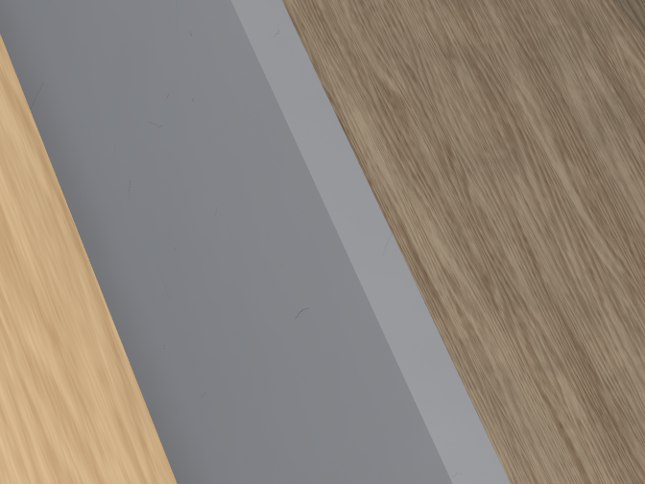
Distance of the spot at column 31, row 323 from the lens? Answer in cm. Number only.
111.4
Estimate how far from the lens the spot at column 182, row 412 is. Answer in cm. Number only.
107
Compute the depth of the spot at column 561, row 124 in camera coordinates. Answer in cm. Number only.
221.2
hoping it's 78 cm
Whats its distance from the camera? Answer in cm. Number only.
221.2
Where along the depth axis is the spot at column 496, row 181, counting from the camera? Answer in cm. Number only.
214.9
